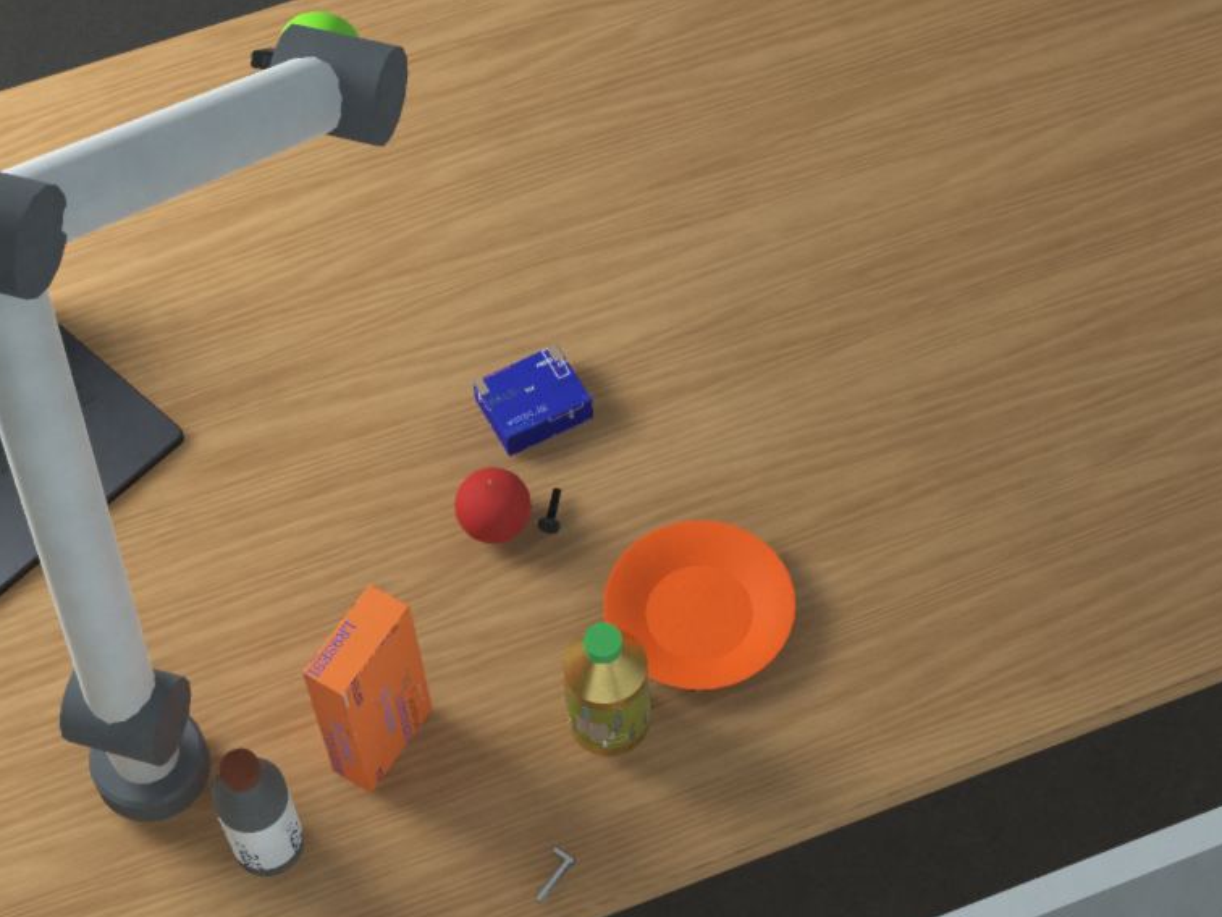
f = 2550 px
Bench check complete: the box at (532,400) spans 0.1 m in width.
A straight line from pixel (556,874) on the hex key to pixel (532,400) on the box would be 0.5 m long.
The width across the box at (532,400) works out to 0.1 m.
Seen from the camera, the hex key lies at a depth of 2.3 m.
